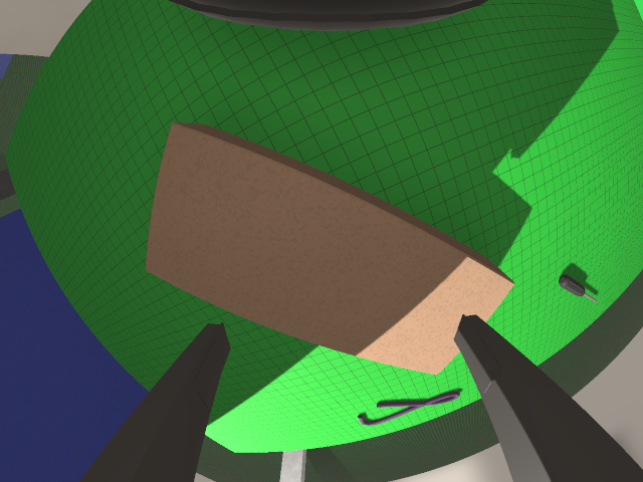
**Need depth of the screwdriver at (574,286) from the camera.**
That's 147 millimeters.

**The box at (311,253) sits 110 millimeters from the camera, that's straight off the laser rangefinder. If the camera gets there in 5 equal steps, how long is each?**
It works out to 22 millimeters.

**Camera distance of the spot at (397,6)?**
79 millimeters from the camera.

